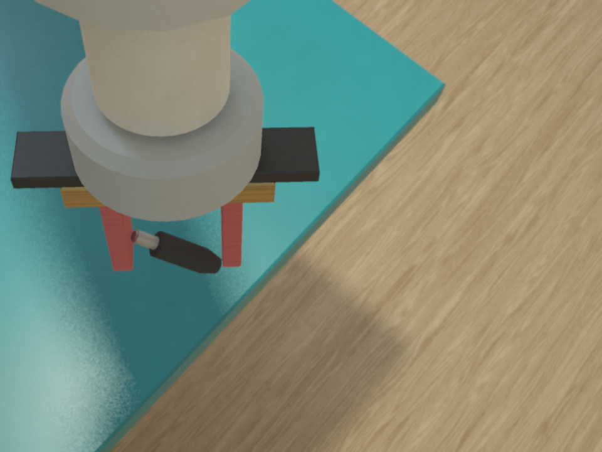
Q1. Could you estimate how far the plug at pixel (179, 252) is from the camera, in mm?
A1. approx. 327 millimeters

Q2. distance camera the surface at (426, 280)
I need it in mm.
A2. approx. 1265 millimeters

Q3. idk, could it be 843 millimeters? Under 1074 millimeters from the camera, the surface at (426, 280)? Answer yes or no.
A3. no

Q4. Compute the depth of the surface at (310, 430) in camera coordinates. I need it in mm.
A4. approx. 1145 millimeters

